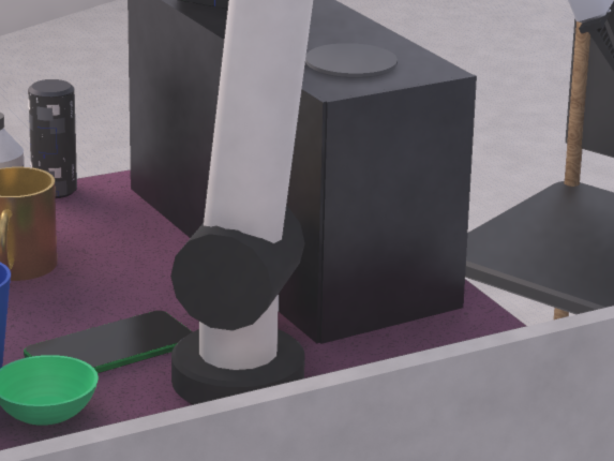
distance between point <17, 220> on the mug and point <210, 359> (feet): 1
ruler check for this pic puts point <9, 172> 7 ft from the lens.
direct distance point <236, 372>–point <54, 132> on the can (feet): 2
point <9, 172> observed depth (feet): 7
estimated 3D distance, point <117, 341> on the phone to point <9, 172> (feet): 1
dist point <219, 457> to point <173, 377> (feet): 1
